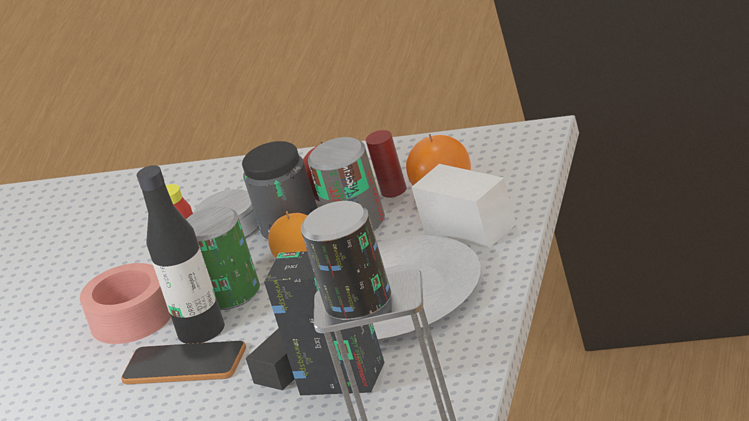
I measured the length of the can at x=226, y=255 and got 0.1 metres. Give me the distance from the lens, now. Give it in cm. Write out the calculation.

Real span ≈ 10.0 cm (from the question)
Opposite edges: (208, 207), (244, 303)
Span in pixels = √((244 − 208)² + (303 − 207)²) = 103 px
Focal length ≈ 3190 px
Distance from the camera = focal length × real span / span in pixels = 3190 × 10.0 / 103 = 309.7 cm
